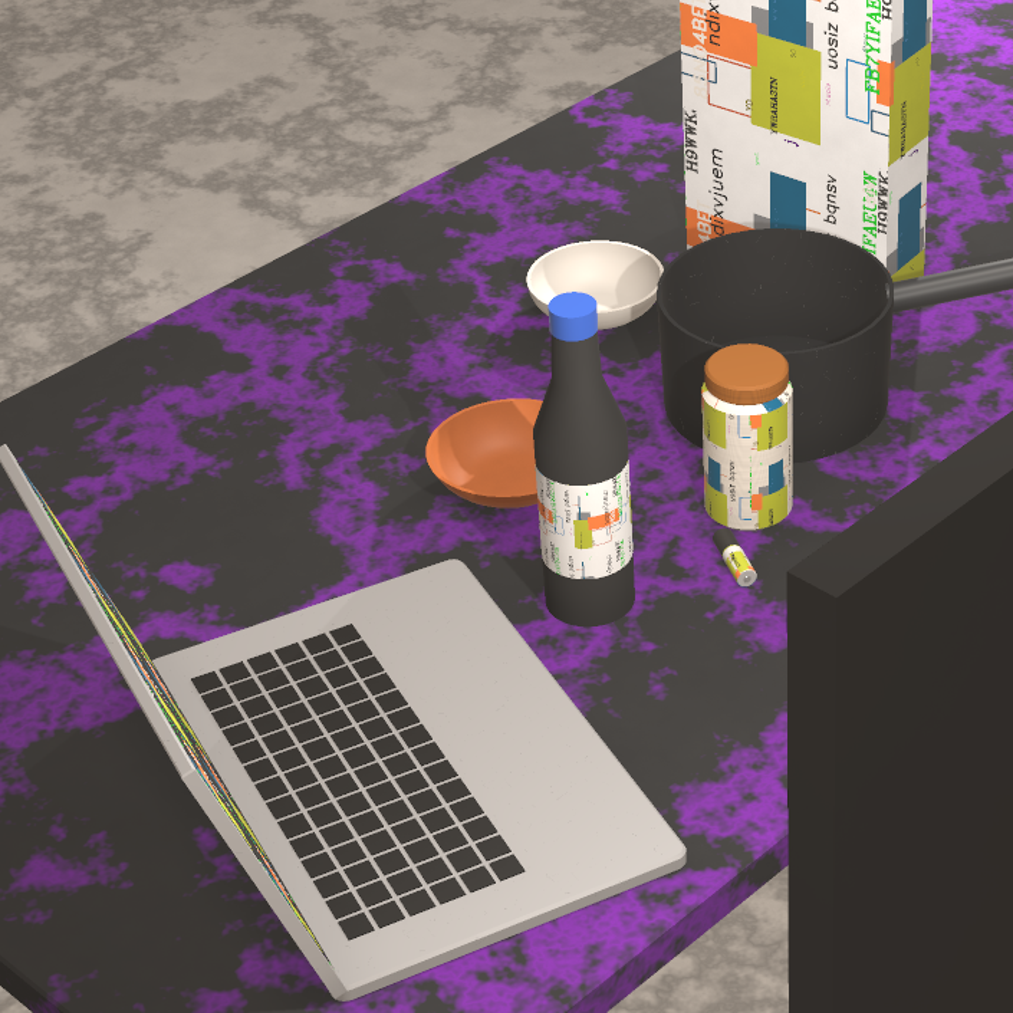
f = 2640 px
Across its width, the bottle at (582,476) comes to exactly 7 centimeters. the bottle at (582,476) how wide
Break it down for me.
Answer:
True size: about 7.0 cm (your figure)
So the width is 7.0 cm.
